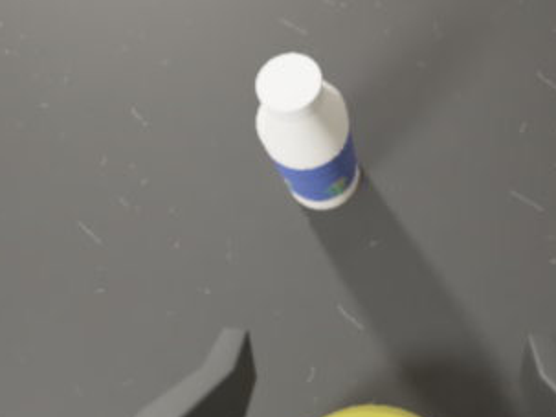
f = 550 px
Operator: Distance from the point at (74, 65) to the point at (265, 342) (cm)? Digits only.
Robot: 28
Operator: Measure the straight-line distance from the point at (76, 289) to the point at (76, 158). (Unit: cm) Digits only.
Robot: 10
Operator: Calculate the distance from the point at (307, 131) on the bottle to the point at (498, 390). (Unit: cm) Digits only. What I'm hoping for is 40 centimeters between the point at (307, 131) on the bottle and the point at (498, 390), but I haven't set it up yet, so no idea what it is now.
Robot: 19.2
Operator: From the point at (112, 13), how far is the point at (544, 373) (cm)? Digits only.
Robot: 44.1
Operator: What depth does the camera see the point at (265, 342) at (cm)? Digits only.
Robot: 33.8
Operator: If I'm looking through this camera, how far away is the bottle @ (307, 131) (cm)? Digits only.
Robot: 26.1
